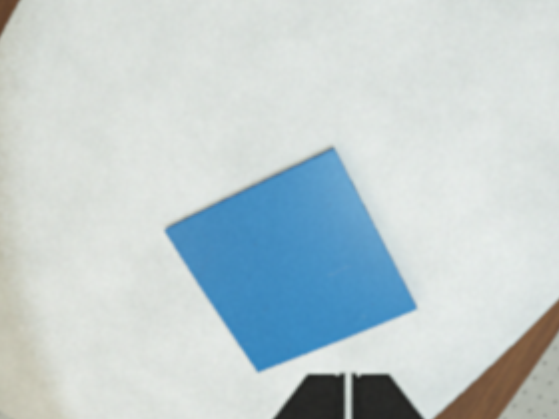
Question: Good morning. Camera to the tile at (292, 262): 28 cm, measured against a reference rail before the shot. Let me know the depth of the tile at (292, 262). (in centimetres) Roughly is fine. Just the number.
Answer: 28

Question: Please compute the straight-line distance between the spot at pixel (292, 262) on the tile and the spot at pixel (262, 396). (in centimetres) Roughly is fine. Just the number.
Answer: 8

